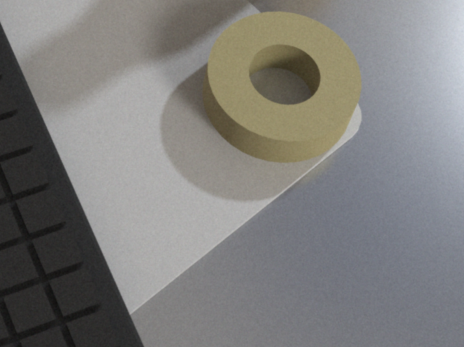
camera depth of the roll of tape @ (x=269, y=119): 518 mm.
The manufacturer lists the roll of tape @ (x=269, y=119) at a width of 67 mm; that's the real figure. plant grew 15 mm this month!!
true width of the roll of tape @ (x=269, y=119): 67 mm.
